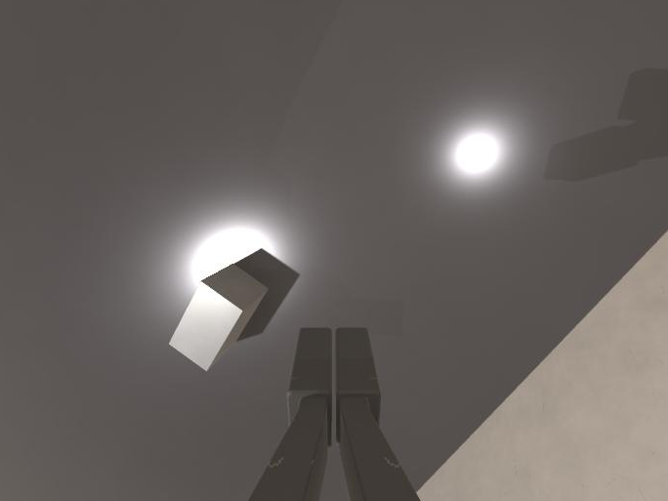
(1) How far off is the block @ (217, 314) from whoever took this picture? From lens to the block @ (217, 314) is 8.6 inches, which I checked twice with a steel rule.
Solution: 8.6 inches
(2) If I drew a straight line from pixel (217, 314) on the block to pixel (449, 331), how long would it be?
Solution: roughly 6.8 inches
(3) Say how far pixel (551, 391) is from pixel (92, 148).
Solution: roughly 29.9 inches
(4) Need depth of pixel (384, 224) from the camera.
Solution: roughly 8.7 inches
